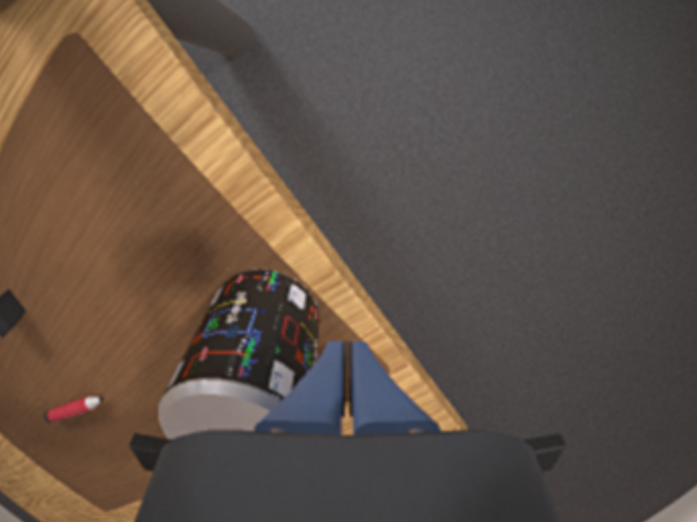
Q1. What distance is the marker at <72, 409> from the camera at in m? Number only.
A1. 0.28

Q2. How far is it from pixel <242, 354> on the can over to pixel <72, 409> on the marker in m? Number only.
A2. 0.287

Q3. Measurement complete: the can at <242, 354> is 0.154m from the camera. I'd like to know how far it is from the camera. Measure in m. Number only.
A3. 0.154

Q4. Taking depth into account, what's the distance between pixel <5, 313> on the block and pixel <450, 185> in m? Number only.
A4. 0.865

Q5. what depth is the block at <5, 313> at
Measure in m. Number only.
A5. 0.222

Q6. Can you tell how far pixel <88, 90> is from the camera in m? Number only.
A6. 0.178

